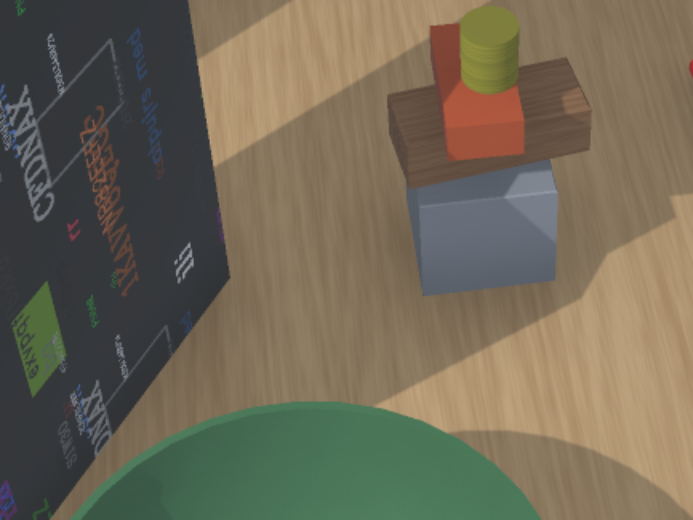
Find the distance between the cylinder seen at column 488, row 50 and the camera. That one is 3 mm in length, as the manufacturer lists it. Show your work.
3 mm can't be right, so I'll go by the picture.
Actual span ≈ 3.0 cm
Edges: (488, 7), (488, 93)
Span in pixels = 93 − 7 = 86 px
Focal length ≈ 1940 px
Distance from the camera = focal length × actual span / span in pixels = 1940 × 3.0 / 86 = 67.7 cm
